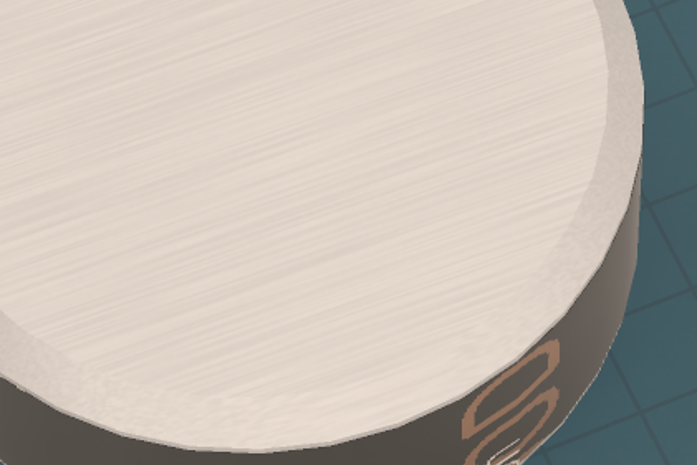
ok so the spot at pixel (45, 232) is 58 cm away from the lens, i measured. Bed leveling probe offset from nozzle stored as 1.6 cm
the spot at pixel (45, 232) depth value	58 cm
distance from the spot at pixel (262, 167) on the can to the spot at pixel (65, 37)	3.5 cm
